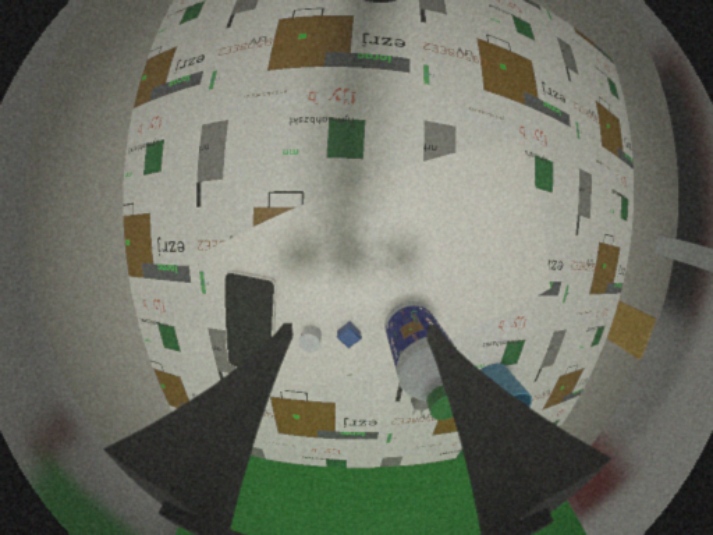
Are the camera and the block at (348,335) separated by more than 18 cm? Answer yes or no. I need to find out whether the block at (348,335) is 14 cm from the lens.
Yes
